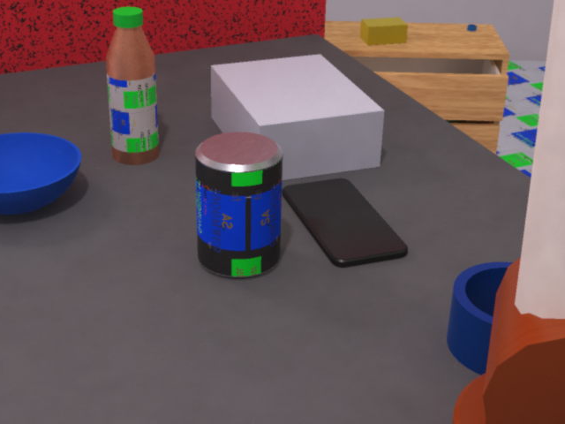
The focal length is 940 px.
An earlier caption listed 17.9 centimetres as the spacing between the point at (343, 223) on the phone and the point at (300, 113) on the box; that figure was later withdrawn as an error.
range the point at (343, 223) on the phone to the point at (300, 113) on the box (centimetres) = 14.3
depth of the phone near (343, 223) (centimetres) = 89.2
